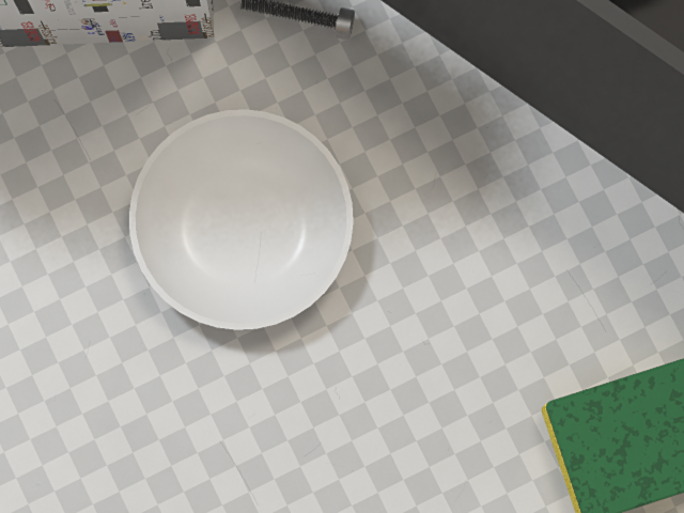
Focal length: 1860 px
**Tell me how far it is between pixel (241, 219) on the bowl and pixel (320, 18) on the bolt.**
0.106 meters

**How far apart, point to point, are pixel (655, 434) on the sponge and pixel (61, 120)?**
0.323 meters

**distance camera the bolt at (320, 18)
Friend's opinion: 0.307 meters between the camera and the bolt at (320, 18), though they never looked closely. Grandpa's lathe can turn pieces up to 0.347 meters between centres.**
0.91 meters

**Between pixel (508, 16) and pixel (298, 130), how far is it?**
0.125 meters

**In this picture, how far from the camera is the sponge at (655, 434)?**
0.863 meters

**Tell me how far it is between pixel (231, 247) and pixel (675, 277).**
0.215 meters

